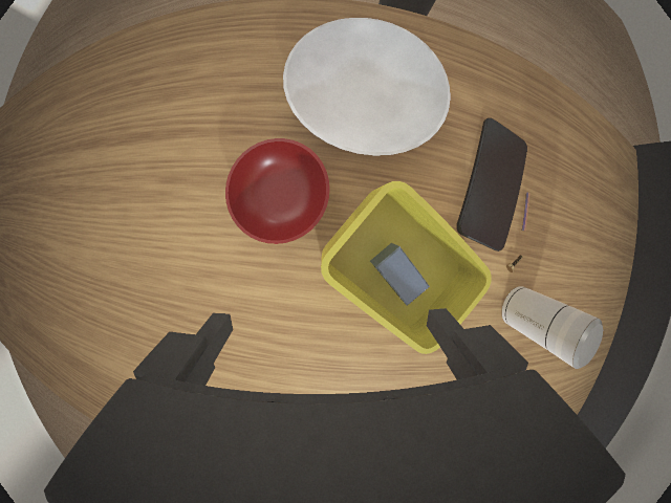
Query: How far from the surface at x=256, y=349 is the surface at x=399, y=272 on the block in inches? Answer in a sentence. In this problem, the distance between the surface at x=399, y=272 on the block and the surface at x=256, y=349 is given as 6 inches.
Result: You said it's 6 inches.
